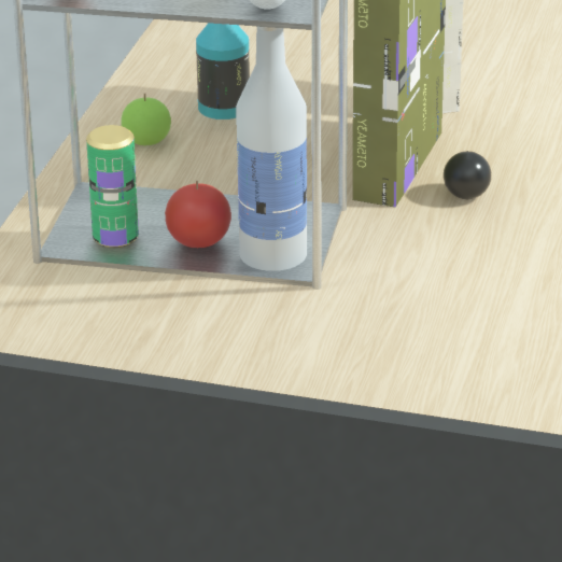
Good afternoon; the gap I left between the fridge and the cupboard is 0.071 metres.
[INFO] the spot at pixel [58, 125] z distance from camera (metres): 4.1
